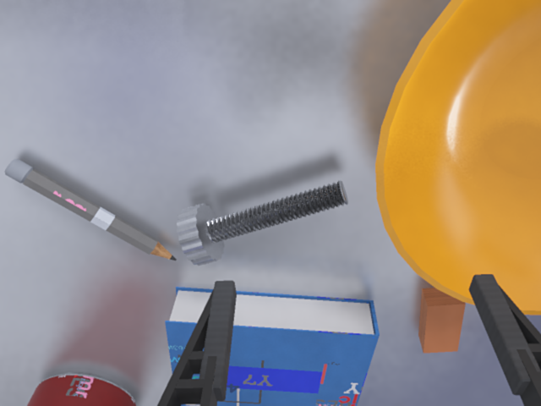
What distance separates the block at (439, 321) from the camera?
About 24 cm.
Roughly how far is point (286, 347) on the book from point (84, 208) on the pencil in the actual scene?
About 13 cm.
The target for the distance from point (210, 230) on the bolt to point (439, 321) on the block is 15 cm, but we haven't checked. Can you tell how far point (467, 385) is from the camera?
About 30 cm.
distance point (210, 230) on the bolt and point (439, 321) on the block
About 14 cm.
